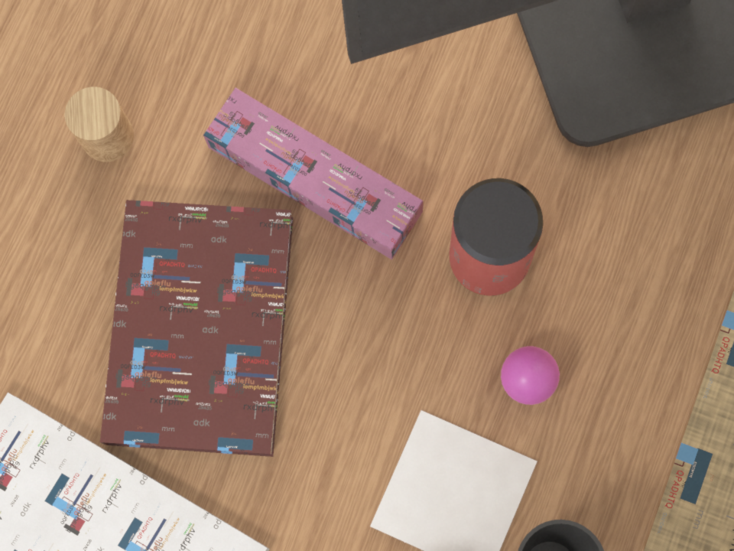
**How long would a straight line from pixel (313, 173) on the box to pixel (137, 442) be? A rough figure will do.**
25 cm

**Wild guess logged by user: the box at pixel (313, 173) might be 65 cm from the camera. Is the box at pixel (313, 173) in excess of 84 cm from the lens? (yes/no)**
yes

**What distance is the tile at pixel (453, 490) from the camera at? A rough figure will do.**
118 cm

